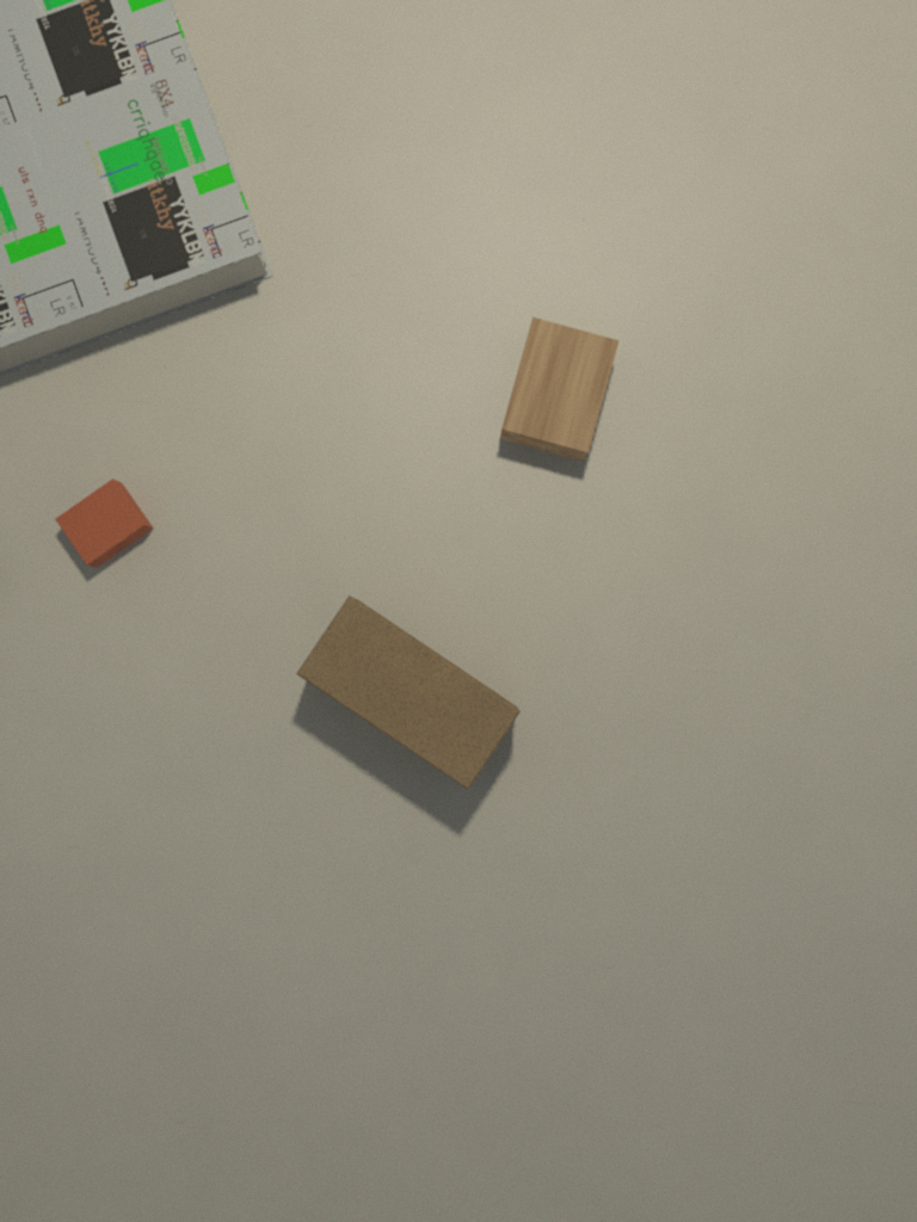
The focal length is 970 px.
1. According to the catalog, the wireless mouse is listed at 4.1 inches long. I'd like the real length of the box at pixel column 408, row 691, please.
3.3 inches
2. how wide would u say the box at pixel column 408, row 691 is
1.5 inches
